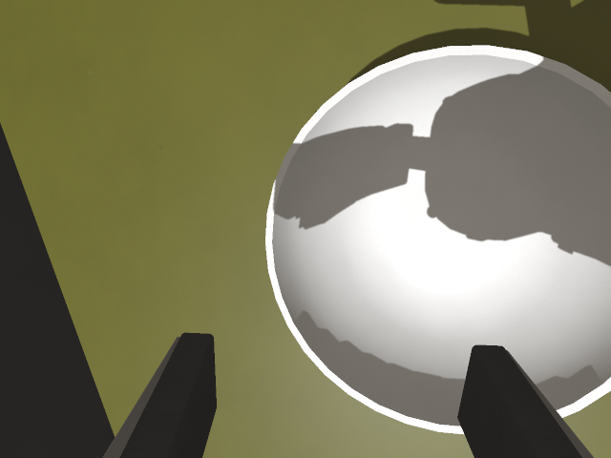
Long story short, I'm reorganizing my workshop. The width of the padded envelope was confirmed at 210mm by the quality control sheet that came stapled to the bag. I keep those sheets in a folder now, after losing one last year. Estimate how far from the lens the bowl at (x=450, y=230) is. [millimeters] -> 183mm
